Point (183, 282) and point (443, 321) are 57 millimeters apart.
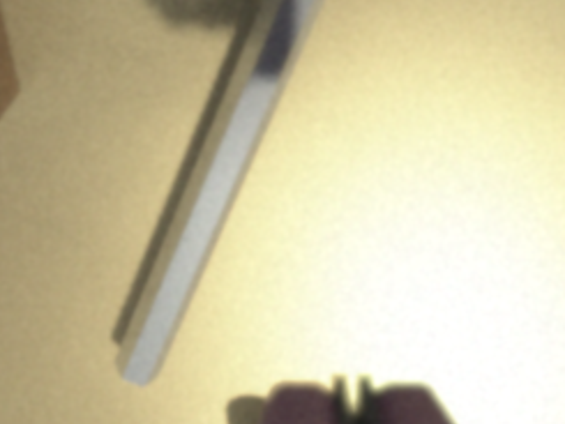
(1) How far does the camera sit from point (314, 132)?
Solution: 169 millimeters
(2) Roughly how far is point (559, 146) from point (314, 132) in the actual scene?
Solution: 48 millimeters
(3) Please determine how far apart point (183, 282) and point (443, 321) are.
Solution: 57 millimeters
